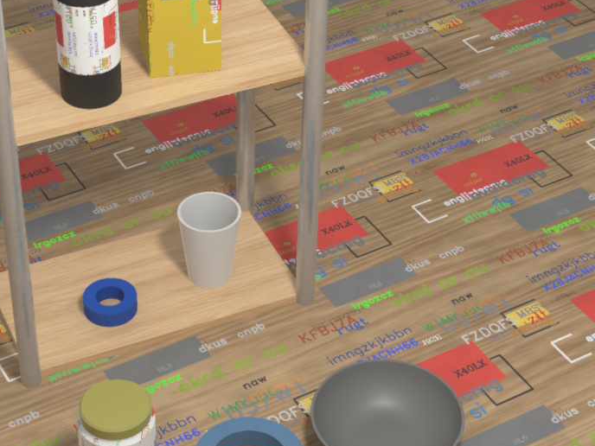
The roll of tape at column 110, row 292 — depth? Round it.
1.7 m.
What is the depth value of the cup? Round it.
1.7 m.
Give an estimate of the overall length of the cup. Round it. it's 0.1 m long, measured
0.1 m.
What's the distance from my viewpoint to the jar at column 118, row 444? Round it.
1.4 m.
